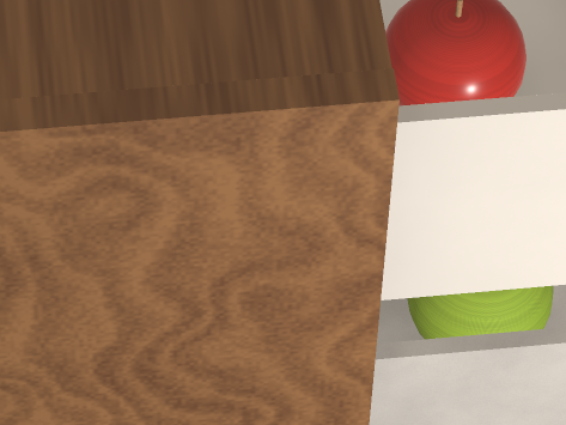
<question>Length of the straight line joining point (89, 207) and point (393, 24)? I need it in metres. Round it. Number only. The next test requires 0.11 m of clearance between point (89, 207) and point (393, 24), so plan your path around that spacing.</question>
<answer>0.2</answer>
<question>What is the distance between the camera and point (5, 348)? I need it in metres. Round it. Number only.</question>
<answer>1.16</answer>
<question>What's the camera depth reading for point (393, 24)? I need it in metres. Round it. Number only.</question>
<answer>1.24</answer>
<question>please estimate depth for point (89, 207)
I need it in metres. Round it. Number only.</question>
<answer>1.09</answer>
